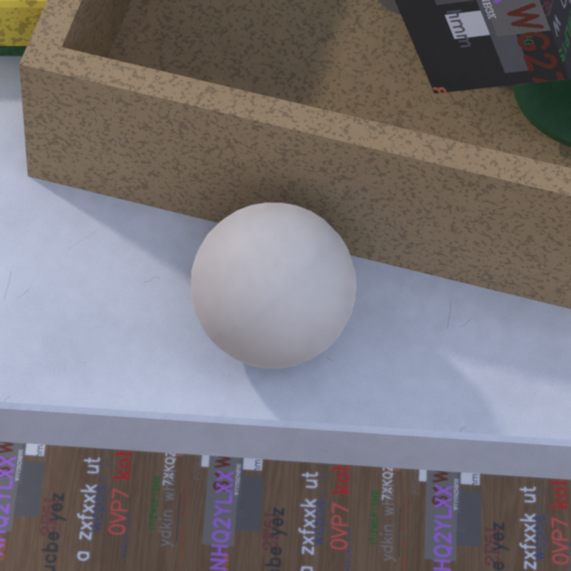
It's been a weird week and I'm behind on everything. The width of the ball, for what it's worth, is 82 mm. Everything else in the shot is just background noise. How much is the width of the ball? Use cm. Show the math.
Actual size = 8.2 cm (from the question)
Answer: 8.2 cm
